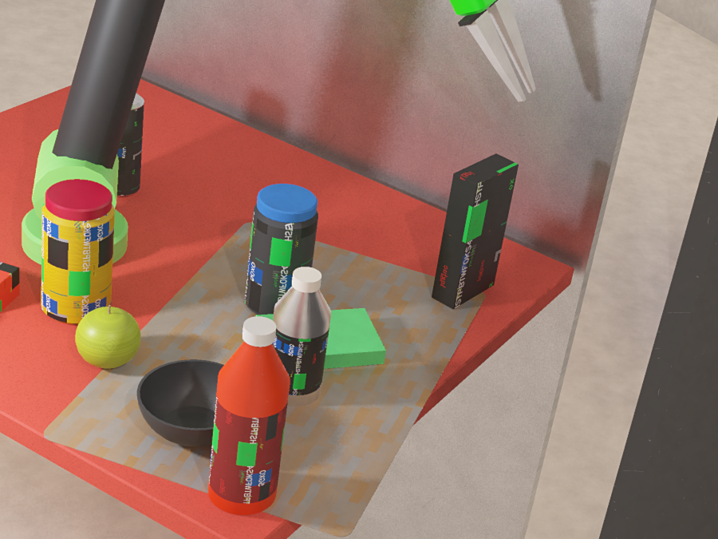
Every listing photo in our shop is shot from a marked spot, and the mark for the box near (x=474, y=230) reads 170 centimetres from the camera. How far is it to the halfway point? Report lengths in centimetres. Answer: 85 centimetres.
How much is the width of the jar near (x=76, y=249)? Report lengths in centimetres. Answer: 8 centimetres.
